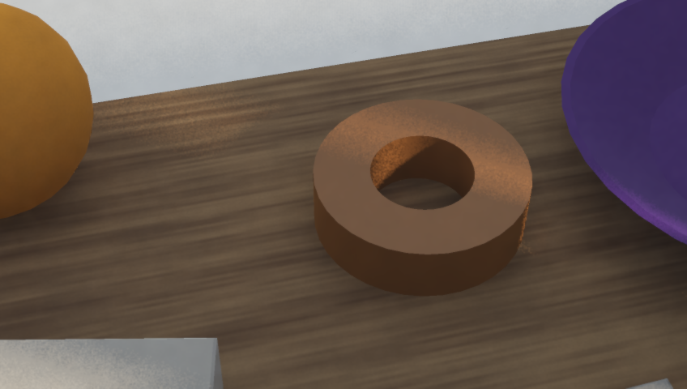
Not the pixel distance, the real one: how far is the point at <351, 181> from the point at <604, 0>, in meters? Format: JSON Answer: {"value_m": 1.398}
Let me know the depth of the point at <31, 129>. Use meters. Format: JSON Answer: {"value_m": 0.314}
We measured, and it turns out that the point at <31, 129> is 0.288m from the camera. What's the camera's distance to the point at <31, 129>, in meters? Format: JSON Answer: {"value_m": 0.288}
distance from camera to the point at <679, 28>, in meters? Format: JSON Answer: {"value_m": 0.364}
